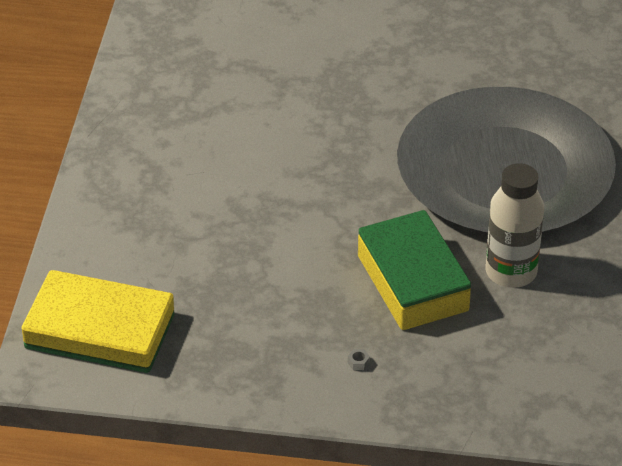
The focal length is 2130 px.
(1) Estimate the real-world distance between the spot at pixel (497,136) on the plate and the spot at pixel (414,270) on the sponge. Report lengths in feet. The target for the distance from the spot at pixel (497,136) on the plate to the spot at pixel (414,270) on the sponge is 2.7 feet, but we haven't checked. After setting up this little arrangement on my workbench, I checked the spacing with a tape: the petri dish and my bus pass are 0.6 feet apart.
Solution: 0.7 feet
